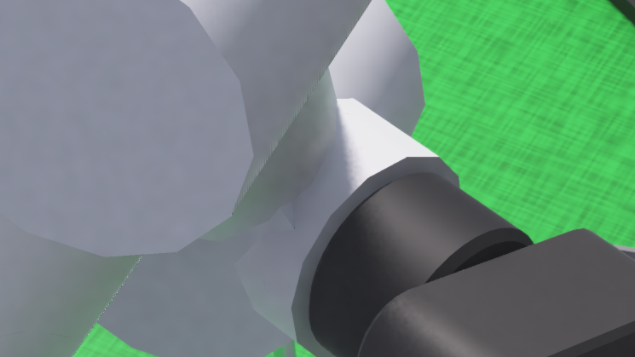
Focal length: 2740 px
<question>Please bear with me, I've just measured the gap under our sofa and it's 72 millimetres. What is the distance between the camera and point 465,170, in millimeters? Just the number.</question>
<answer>1347</answer>
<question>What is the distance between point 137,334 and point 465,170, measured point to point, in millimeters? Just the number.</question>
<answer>472</answer>
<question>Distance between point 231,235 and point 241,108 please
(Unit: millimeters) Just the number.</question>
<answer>204</answer>
